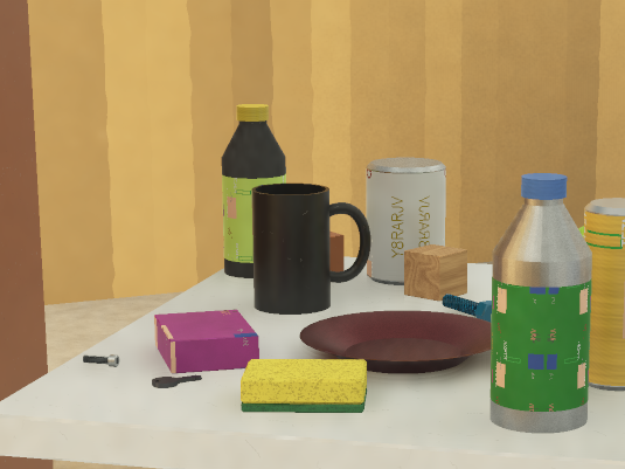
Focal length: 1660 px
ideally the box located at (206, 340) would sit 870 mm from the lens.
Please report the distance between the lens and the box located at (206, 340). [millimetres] 1245 mm
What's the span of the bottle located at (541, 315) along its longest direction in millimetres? 172 mm
